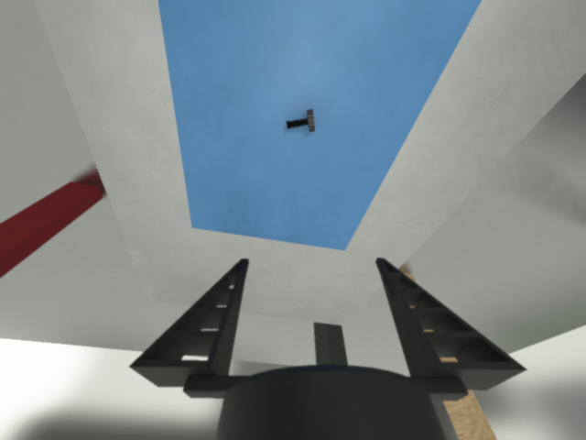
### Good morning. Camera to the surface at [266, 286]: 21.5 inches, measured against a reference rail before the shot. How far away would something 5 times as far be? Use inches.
Going by the figure you gave, it's 107.5 inches.

